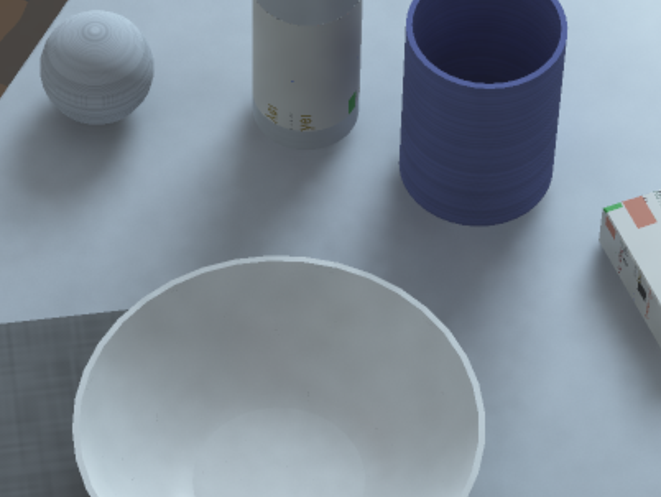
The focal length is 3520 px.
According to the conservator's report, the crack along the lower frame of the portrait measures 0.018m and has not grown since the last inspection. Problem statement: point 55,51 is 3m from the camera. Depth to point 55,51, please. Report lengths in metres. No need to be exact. 3m.
